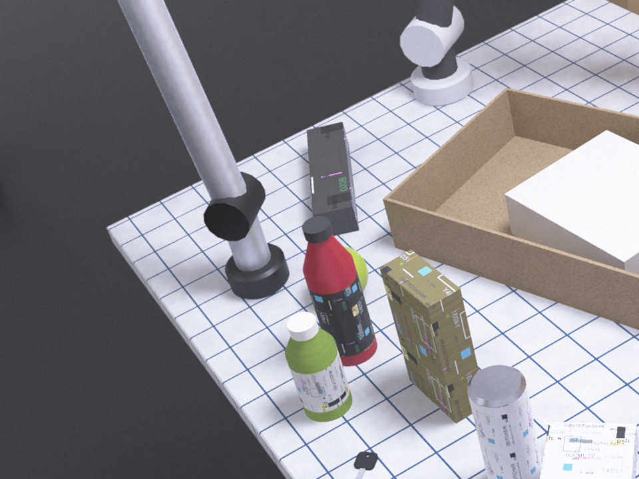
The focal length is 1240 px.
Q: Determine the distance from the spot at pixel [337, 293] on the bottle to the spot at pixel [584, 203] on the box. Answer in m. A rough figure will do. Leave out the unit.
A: 0.3
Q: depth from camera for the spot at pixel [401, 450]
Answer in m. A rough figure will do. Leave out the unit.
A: 1.3
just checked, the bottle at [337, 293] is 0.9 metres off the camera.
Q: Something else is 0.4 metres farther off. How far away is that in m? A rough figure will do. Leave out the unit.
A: 1.3
